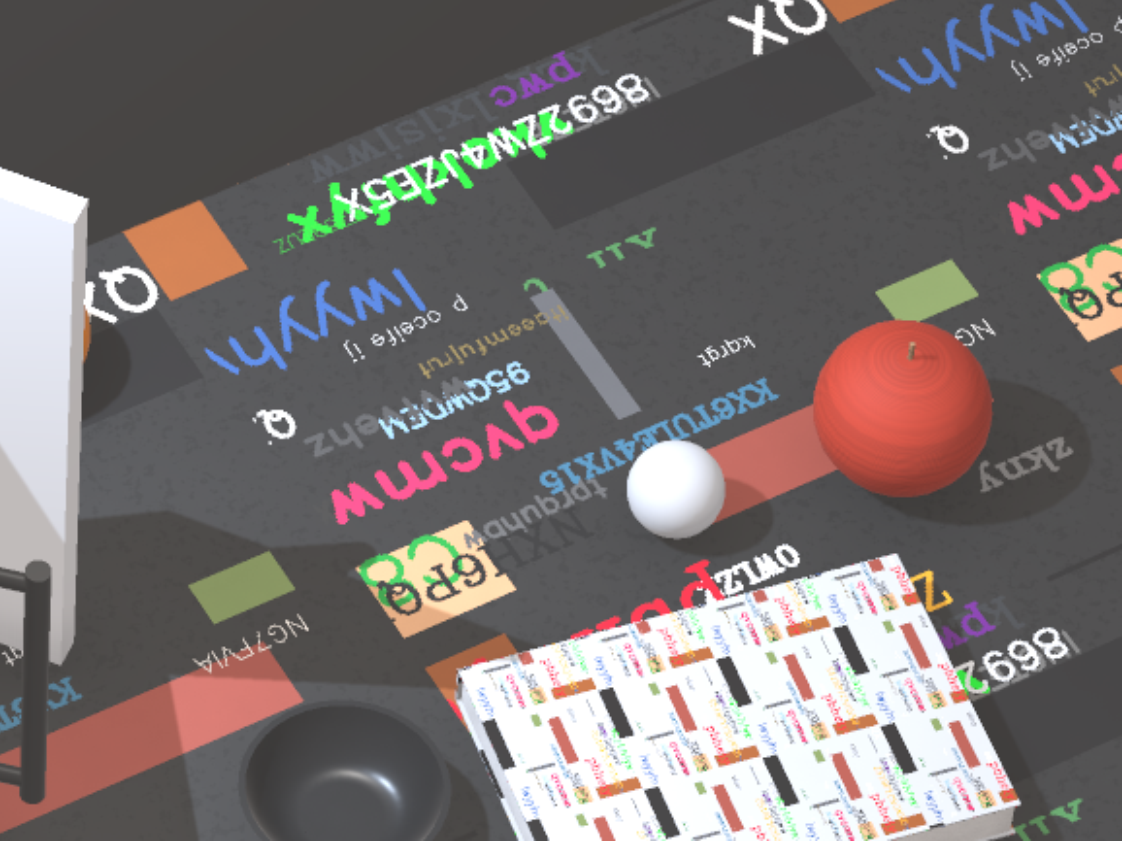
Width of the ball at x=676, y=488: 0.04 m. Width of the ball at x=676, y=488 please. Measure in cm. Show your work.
Real size ~ 4.0 cm, as given
There's nothing to calculate: the width is 4.0 cm.
